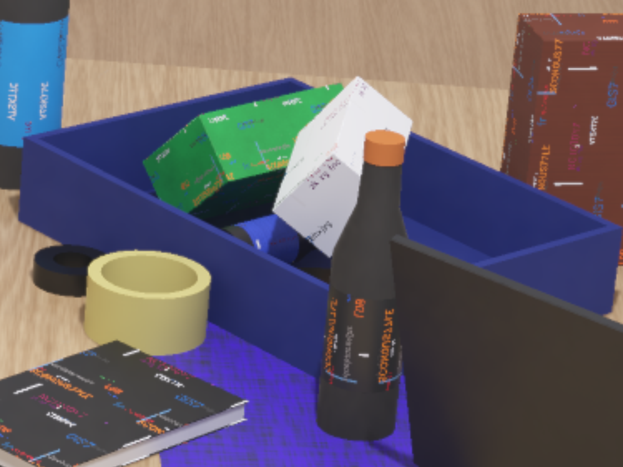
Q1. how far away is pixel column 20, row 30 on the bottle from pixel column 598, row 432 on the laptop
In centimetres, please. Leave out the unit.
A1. 78

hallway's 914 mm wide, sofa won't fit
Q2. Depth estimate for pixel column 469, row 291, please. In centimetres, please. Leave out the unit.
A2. 266

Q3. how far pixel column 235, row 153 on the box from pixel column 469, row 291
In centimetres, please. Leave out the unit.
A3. 53

